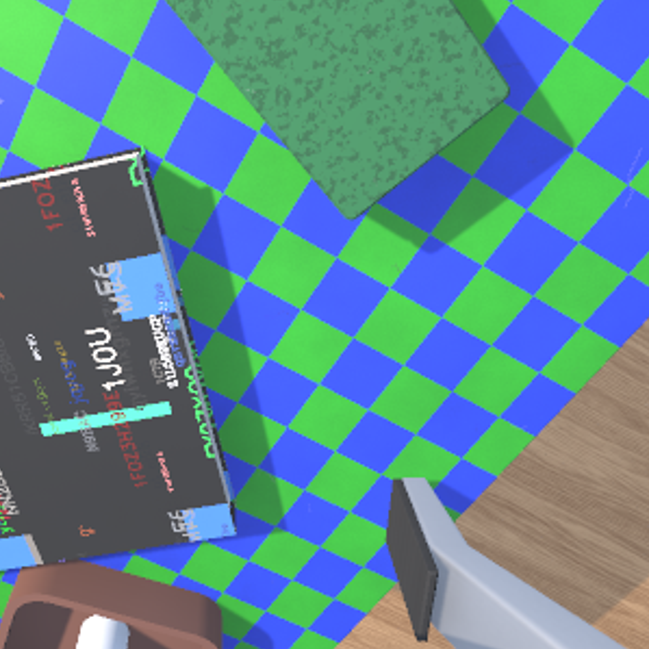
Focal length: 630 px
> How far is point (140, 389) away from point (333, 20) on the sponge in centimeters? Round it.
About 14 centimeters, straight-line.
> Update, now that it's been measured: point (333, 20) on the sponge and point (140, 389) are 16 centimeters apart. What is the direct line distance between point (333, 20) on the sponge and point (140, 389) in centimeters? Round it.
Based on your figure, 16 centimeters.
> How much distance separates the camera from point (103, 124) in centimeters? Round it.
Depth: 24 centimeters.
